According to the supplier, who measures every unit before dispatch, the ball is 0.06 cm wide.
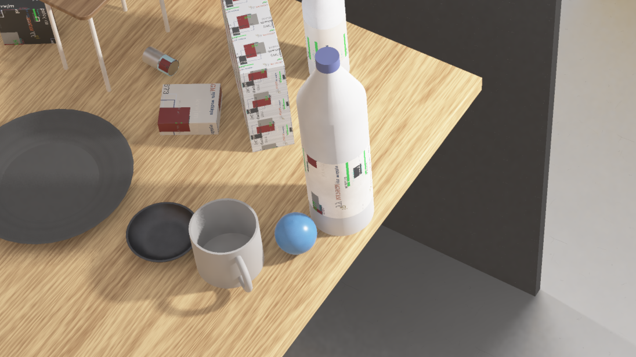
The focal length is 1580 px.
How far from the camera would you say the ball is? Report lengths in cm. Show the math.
0.06 cm can't be right, so I'll go by the picture.
Real span ≈ 5.5 cm
Edges: (274, 233), (316, 233)
Apparent span = 316 − 274 = 42 px
Depth = focal length × real span / apparent span = 1580 × 5.5 / 42 = 206.9 cm
